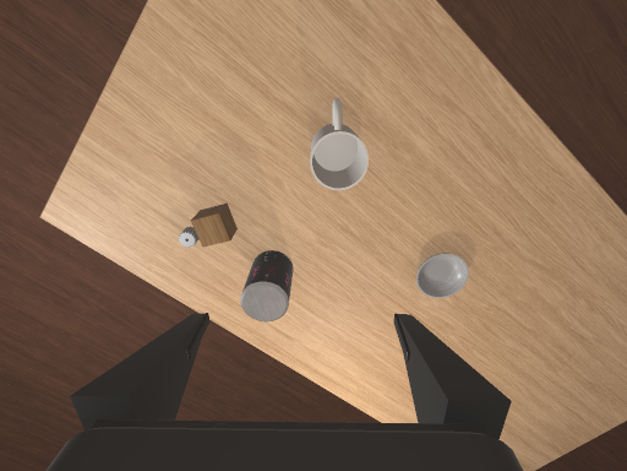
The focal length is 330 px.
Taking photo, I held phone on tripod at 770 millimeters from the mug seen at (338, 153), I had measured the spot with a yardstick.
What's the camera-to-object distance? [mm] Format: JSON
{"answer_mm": 770}

